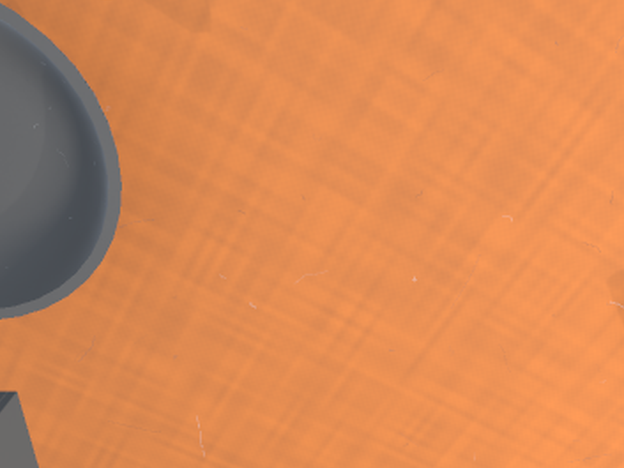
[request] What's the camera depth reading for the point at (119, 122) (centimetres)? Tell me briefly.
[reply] The z-distance from the camera to the point at (119, 122) is 17 cm.
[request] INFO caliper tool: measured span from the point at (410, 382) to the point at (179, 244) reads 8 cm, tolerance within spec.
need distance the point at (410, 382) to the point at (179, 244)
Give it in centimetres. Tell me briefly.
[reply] A string stretched from the point at (410, 382) to the point at (179, 244) would measure 8 cm.
